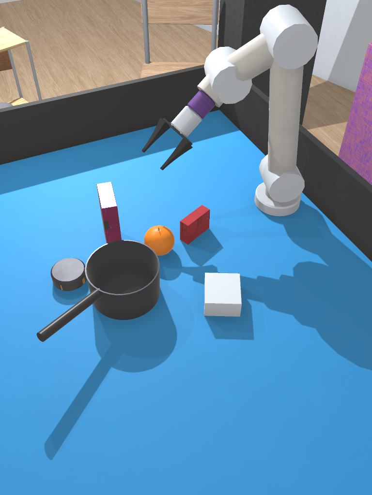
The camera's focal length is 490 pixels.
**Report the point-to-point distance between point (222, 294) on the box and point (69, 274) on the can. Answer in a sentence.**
My estimate is 37.3 cm.

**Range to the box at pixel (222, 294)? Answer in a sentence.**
It's about 112.7 cm away.

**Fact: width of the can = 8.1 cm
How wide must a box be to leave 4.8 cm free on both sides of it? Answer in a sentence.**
Going by the figure you gave, it's 17.7 cm.

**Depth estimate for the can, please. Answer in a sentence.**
The camera is 118 cm from the can.

